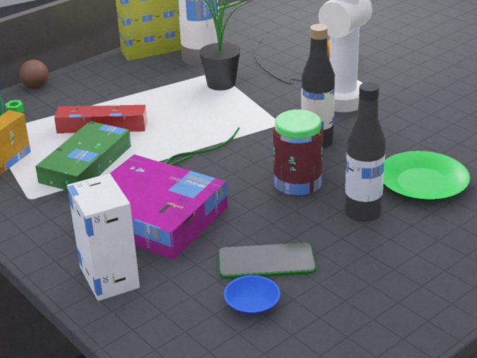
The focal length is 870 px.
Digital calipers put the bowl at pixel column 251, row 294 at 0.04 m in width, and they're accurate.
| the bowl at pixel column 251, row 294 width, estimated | 0.04 m |
